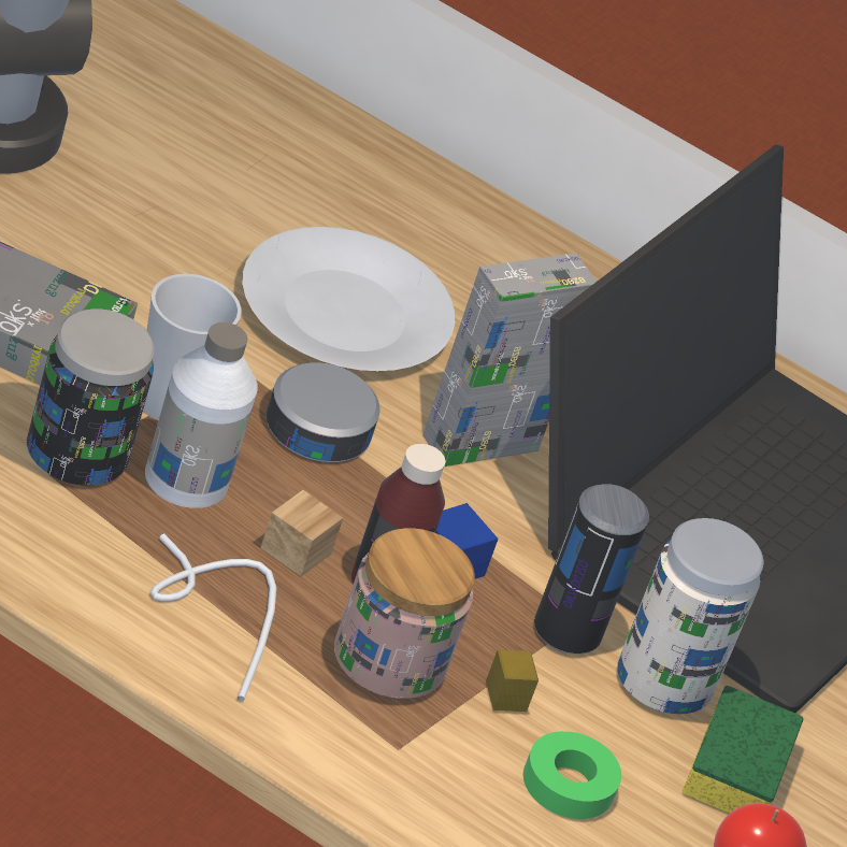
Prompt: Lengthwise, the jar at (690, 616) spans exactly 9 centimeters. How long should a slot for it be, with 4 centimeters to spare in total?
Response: 13 centimeters

